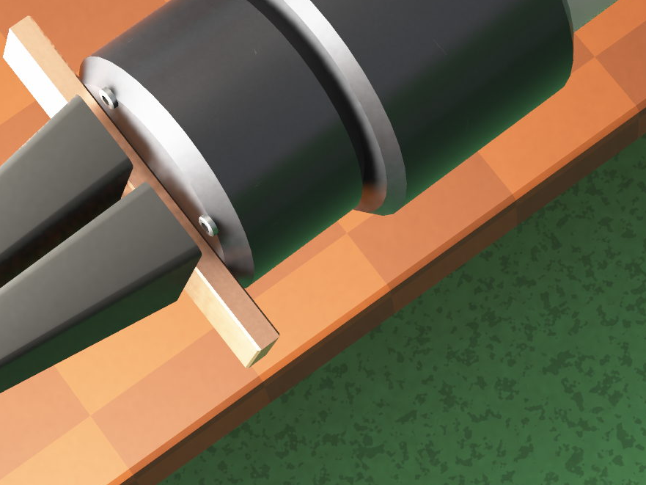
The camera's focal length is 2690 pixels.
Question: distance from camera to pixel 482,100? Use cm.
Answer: The distance between the lens and pixel 482,100 is 57.7 cm.

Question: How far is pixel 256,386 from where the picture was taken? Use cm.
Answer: The depth of pixel 256,386 is 92 cm.

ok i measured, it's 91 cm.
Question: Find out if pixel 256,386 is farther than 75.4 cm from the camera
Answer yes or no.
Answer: yes

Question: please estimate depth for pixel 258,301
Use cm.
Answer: The depth at pixel 258,301 is 91.8 cm.

